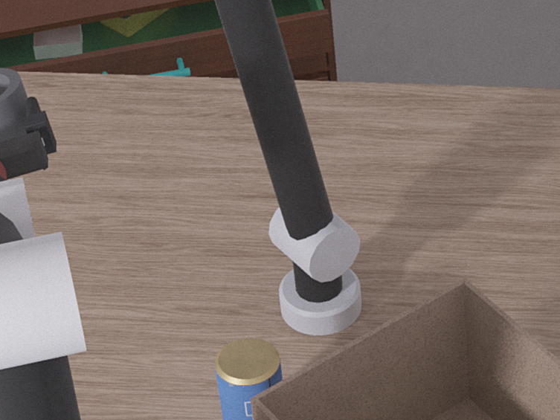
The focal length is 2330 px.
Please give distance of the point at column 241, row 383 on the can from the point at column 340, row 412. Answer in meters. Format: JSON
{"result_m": 0.1}
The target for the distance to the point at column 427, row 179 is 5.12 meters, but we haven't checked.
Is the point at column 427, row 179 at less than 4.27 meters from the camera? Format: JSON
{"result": true}
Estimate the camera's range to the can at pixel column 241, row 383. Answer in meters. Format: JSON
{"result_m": 2.31}
